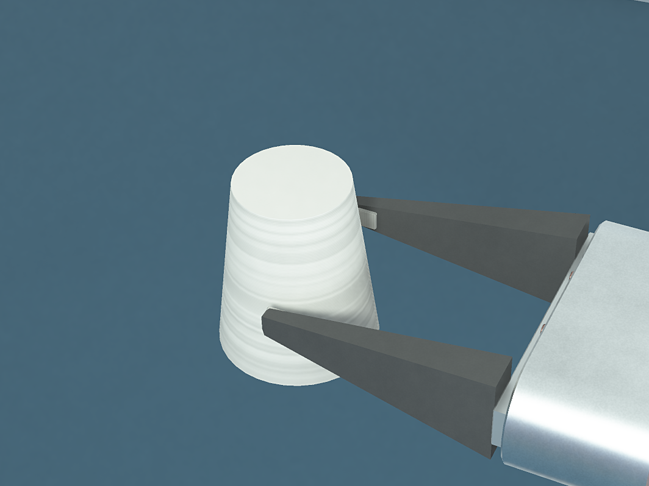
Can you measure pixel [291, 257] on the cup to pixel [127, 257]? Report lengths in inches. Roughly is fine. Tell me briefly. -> 75 inches or so.
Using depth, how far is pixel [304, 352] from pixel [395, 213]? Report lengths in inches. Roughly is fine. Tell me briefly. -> Approximately 3 inches.
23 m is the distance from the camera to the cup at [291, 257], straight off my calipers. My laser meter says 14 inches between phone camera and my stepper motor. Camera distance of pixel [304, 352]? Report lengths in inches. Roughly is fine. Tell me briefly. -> The camera is 23 inches from pixel [304, 352].
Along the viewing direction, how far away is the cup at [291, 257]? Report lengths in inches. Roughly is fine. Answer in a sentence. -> I think there's been a mix-up: it looks like 23 inches, not 23 m.
